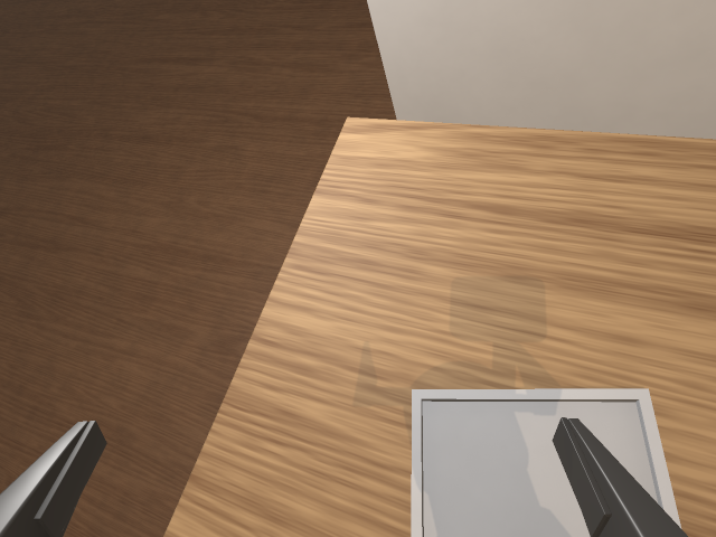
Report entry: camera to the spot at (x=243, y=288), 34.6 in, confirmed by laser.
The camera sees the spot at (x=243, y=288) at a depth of 34.6 in.
